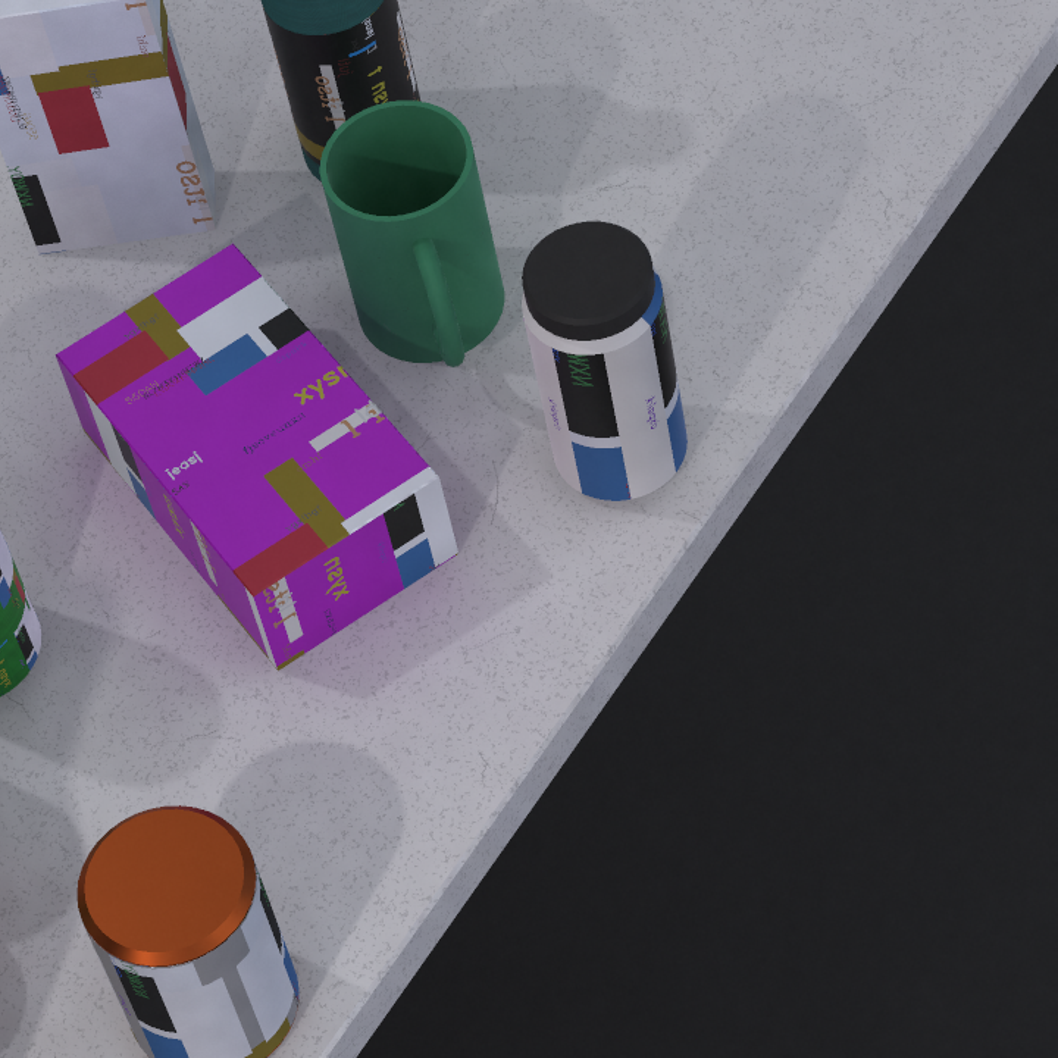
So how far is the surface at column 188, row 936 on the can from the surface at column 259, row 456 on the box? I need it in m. approx 0.27 meters
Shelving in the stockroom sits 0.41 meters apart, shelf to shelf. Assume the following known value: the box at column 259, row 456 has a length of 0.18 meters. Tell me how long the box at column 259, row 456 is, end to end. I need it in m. It's 0.18 meters, as stated.
